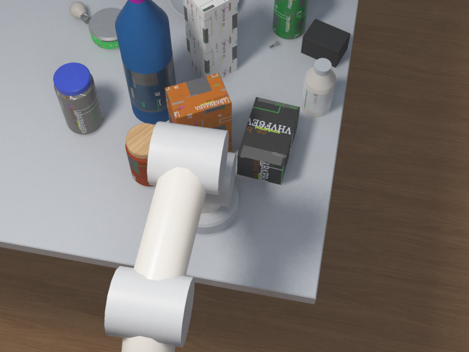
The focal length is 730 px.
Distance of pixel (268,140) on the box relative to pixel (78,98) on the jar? They're about 34 centimeters apart.
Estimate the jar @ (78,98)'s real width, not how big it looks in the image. Probably around 7 centimeters.
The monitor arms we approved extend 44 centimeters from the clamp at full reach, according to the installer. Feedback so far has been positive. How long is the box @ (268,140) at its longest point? It measures roughly 14 centimeters.
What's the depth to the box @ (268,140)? Around 127 centimeters.
